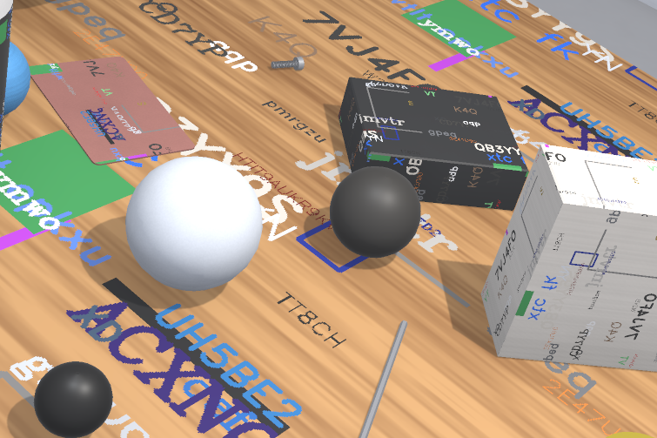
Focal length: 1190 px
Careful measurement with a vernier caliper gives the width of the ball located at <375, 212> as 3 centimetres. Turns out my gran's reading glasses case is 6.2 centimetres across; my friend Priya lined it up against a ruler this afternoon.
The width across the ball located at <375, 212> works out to 3 centimetres.
